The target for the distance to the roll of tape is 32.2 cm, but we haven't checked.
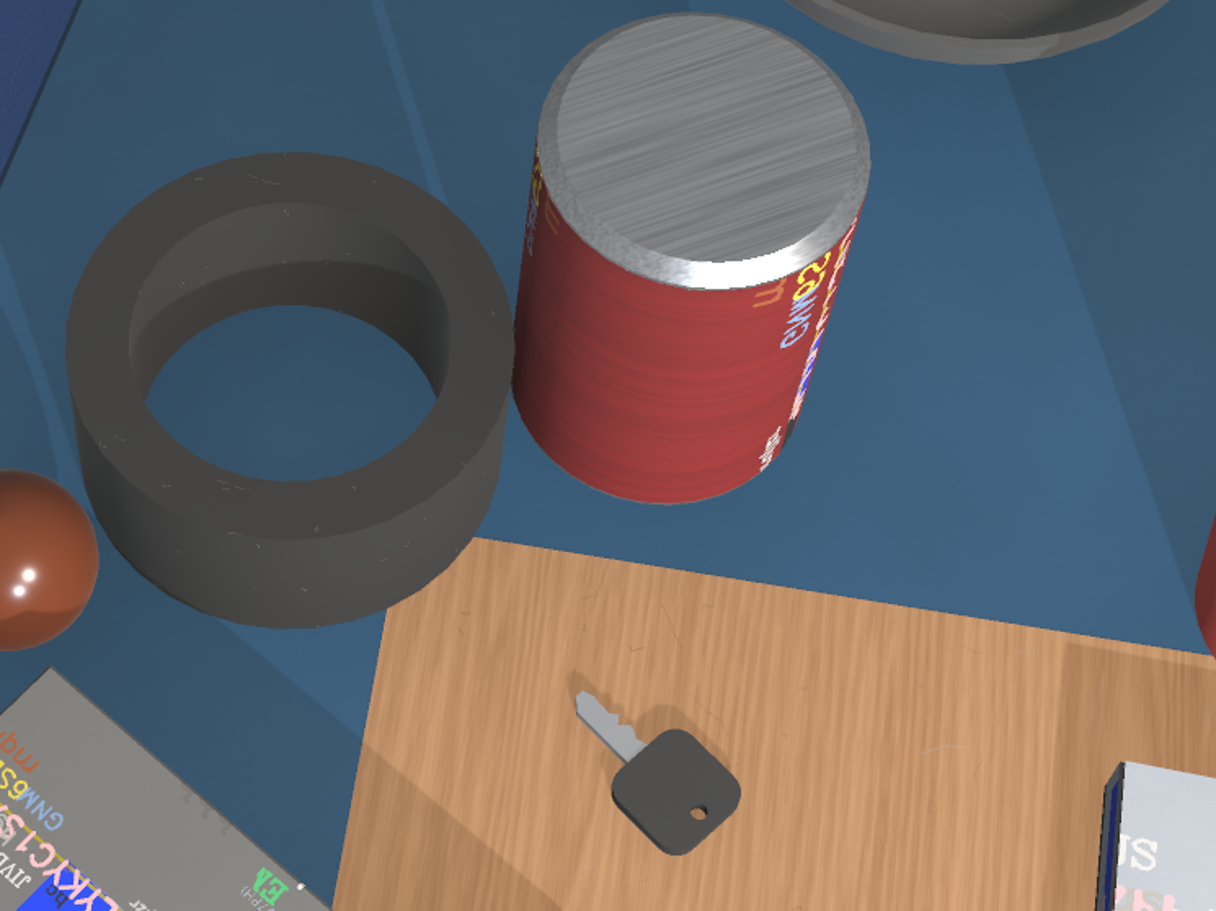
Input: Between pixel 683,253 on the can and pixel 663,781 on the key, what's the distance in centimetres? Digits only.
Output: 13.2
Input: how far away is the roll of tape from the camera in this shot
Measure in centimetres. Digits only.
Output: 72.6
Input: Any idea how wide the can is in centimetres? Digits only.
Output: 7.1
